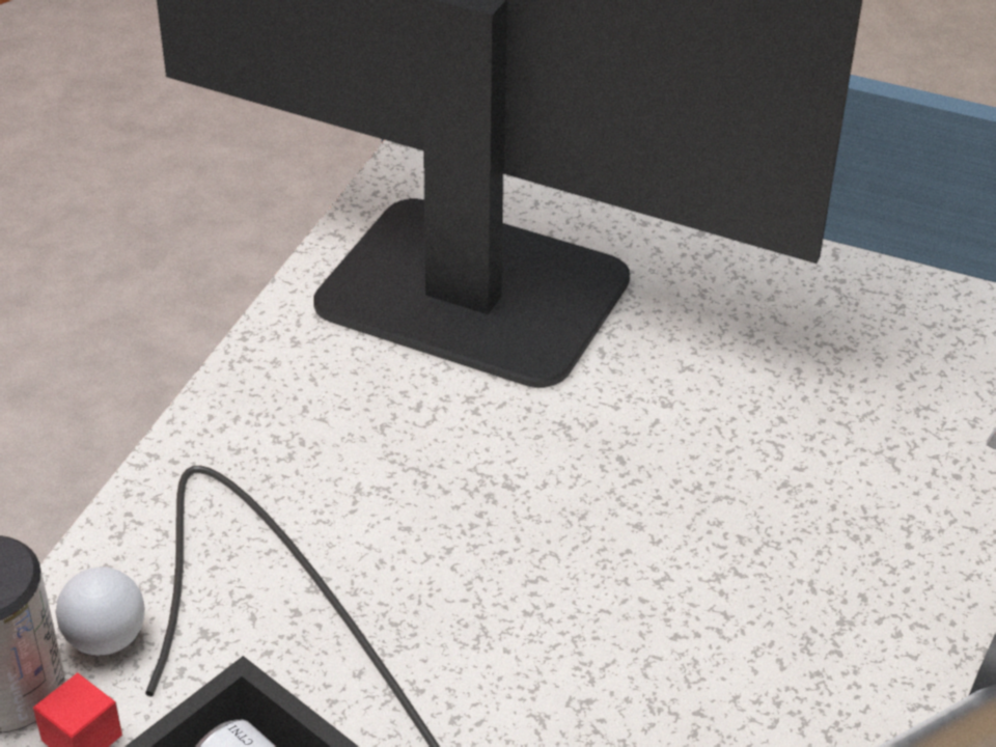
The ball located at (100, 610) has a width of 2 inches.
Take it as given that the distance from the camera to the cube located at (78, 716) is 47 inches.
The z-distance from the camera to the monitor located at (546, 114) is 56 inches.
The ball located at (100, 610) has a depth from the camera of 49 inches.
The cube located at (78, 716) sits 47 inches from the camera.
